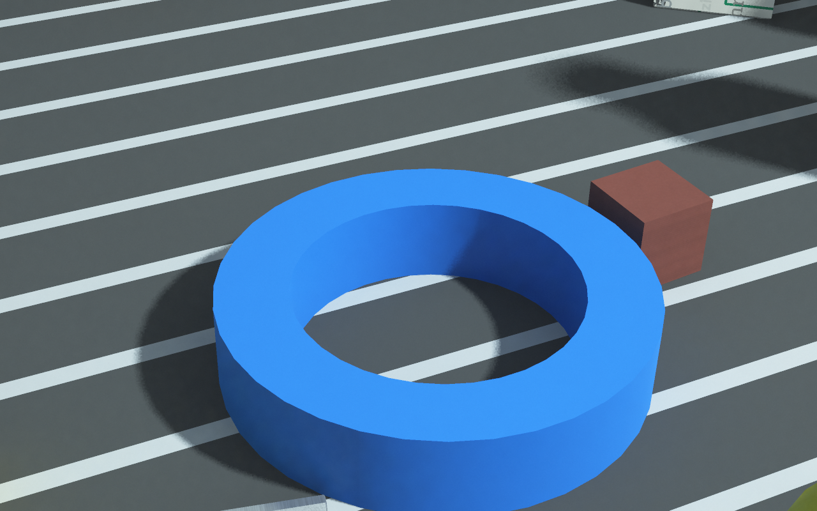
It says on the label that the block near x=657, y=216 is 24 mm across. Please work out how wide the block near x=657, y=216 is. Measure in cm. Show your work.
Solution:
Physical size ≈ 2.4 cm (your figure)
So the width is 2.4 cm.
